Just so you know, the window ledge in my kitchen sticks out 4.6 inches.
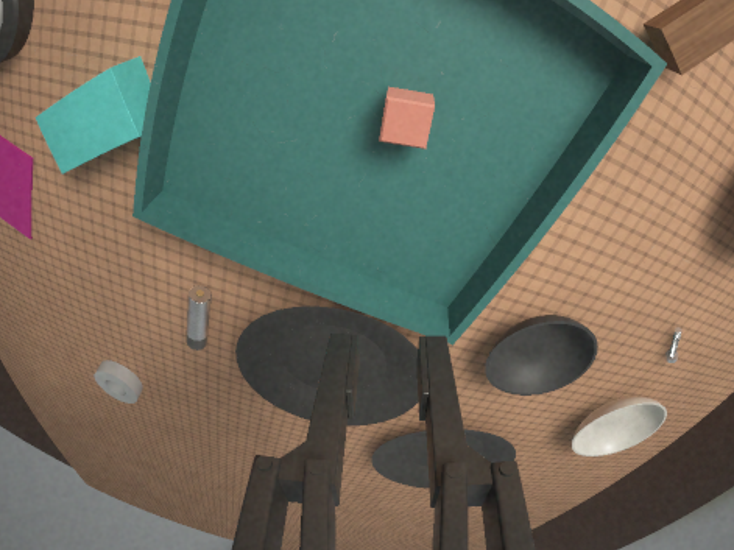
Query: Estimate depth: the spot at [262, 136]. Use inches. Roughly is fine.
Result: 10
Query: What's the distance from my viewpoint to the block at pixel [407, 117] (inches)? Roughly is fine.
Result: 8
